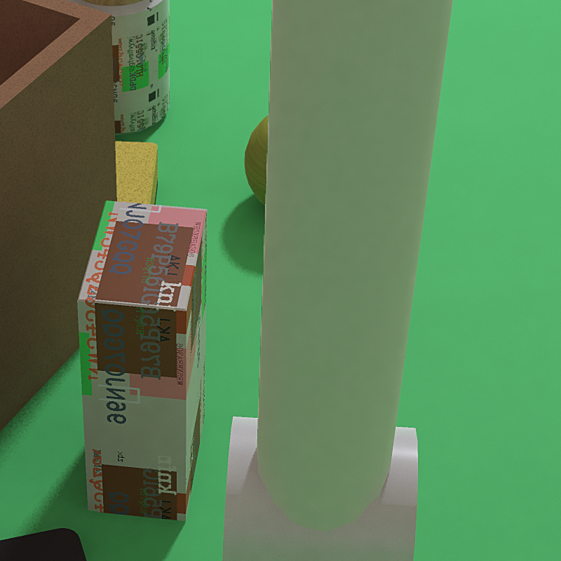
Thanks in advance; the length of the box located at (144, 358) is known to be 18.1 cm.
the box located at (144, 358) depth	90.4 cm.
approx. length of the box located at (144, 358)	18.1 cm.
